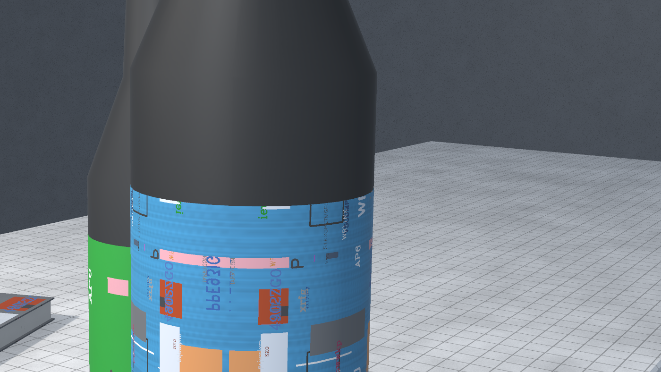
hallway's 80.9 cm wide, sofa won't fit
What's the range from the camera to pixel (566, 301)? 78.1 cm
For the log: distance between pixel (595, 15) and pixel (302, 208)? 333.3 cm
